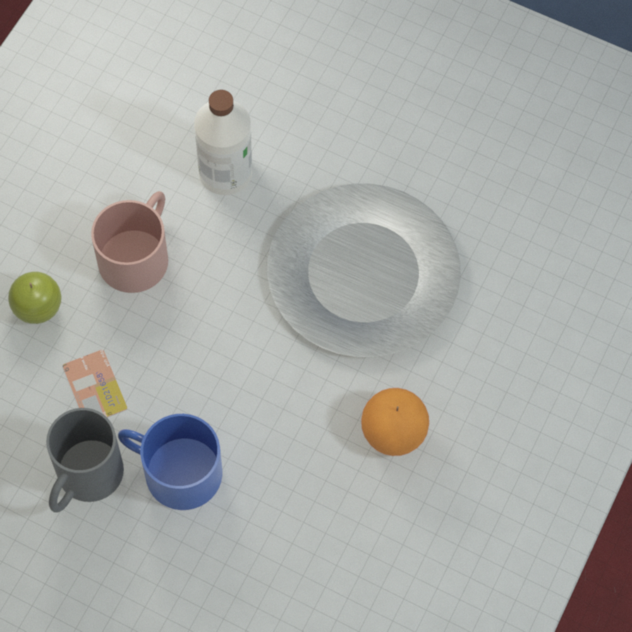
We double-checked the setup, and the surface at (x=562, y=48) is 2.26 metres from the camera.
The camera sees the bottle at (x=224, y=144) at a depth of 2.05 metres.
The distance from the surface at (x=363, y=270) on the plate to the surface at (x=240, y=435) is 0.27 metres.
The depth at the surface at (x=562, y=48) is 2.26 metres.
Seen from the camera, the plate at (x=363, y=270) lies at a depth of 2.11 metres.
